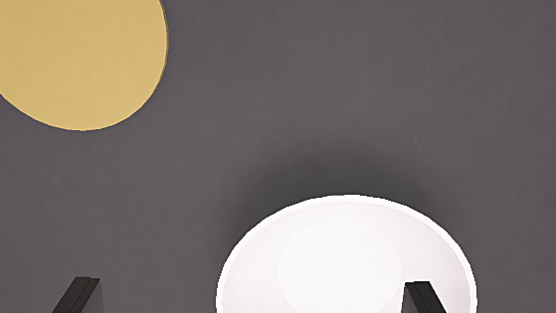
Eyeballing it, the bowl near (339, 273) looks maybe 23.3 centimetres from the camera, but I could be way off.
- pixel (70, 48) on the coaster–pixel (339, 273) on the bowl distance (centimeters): 18.9
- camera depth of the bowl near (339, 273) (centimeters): 27.5
